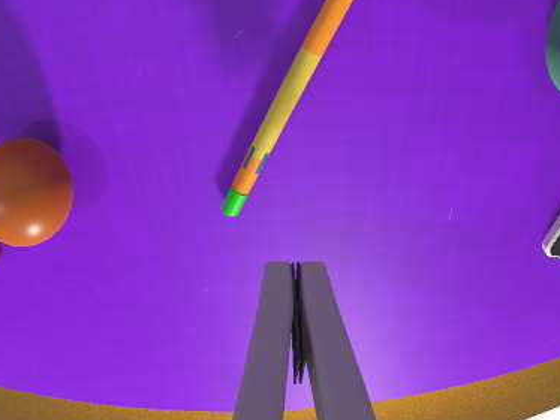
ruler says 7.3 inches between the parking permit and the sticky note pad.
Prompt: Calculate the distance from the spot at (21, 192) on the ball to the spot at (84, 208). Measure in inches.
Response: 2 inches.

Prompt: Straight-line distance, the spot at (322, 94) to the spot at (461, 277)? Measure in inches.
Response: 5.4 inches.

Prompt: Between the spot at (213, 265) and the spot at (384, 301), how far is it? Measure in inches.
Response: 3.9 inches.

